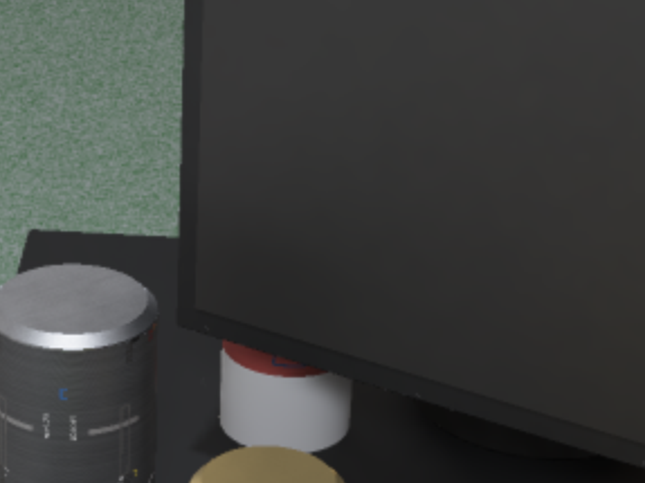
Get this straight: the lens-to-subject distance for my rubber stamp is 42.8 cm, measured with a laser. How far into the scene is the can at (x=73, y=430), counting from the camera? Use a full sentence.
Seen from the camera, the can at (x=73, y=430) lies at a depth of 87.9 cm.
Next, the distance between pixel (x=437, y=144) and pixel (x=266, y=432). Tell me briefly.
Straight-line distance, pixel (x=437, y=144) to pixel (x=266, y=432): 20 cm.
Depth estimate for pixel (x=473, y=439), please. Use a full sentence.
The distance from the camera to pixel (x=473, y=439) is 103.5 cm.
